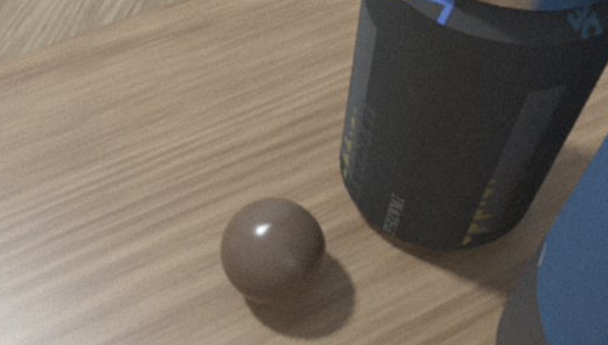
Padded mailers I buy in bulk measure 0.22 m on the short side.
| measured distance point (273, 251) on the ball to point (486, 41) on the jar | 0.077 m |
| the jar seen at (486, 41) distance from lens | 0.153 m |
